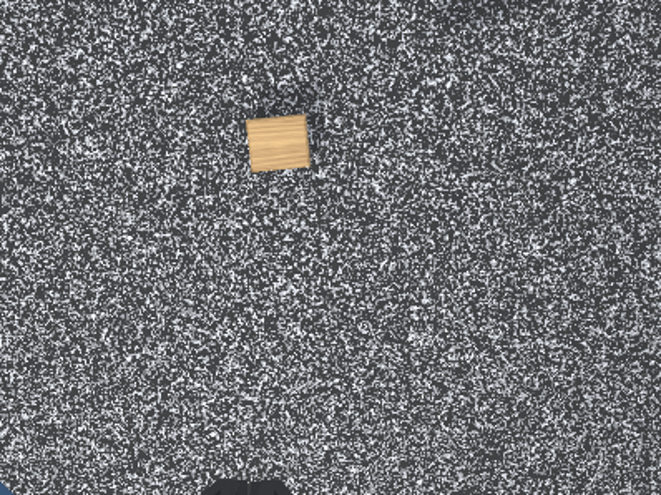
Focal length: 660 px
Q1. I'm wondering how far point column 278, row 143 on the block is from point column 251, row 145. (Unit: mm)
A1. 12

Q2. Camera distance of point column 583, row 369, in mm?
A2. 367

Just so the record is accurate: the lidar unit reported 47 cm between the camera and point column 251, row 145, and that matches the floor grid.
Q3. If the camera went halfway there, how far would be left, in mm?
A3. 235

